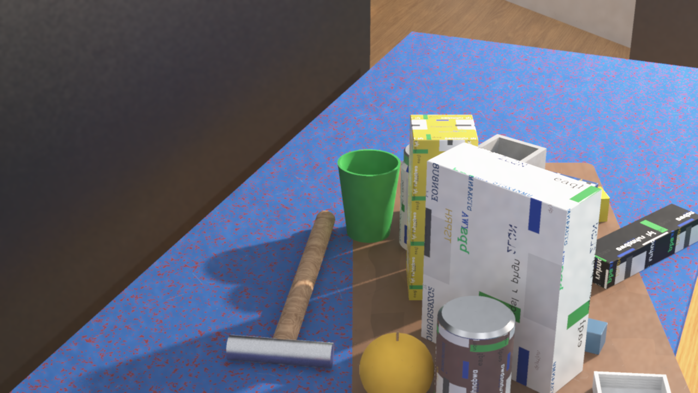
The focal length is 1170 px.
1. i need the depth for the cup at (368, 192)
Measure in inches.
56 inches.
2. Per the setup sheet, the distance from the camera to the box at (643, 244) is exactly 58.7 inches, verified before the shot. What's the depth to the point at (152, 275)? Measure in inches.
58.9 inches.
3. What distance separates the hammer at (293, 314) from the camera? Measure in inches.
53.7 inches.
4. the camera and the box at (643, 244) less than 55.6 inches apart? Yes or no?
No.
